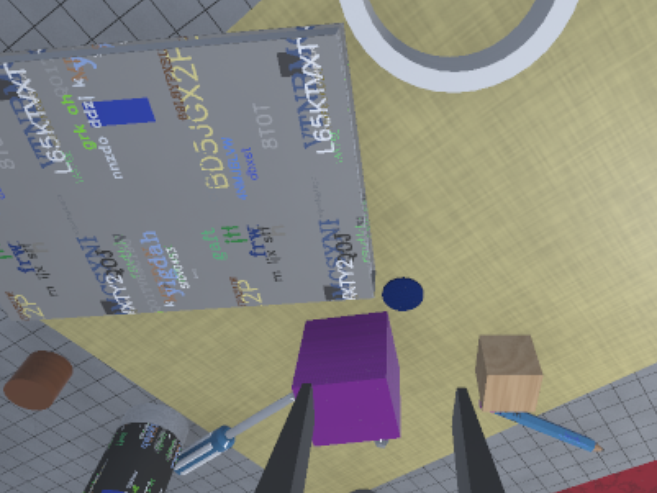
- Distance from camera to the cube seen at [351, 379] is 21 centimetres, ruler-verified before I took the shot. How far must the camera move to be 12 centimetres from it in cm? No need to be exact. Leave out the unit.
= 9
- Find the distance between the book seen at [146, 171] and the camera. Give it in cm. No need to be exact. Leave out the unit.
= 19
